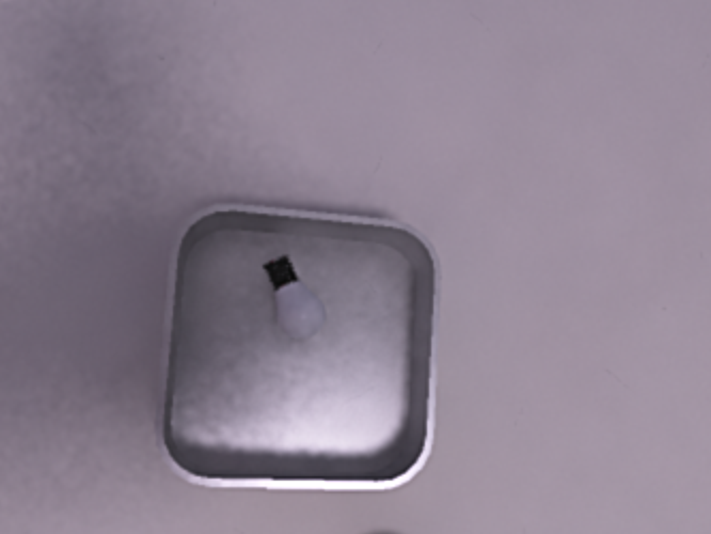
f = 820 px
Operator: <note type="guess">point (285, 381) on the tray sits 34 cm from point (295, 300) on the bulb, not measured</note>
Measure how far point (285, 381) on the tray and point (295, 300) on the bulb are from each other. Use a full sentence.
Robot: Going straight from point (285, 381) on the tray to point (295, 300) on the bulb covers 3.7 cm.
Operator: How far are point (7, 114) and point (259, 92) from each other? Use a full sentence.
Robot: Point (7, 114) and point (259, 92) are 9.9 cm apart.
